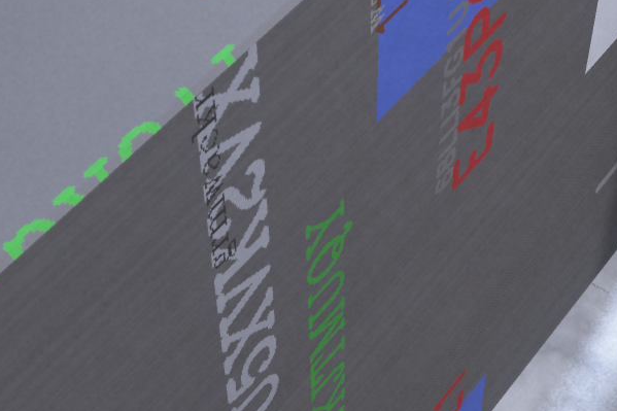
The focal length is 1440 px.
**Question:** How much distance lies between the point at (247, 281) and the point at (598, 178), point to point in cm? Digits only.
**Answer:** 15.2

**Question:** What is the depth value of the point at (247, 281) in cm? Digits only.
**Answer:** 20

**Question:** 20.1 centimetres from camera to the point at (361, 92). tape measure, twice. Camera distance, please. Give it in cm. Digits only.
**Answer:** 20.1

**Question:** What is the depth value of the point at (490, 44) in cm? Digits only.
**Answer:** 23.4

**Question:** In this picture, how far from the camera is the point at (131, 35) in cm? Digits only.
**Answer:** 17

